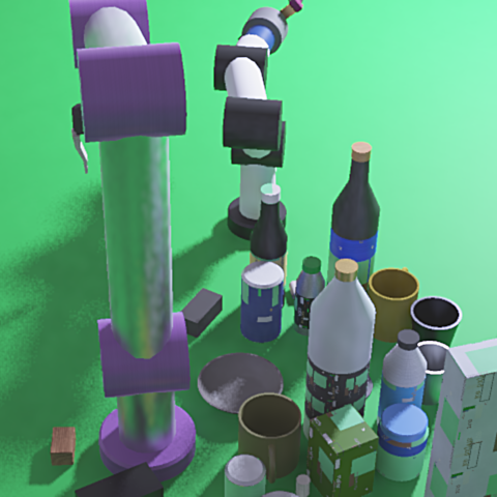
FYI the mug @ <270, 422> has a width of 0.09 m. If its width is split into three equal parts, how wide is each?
0.03 m
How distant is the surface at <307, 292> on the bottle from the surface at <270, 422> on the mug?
around 0.25 m
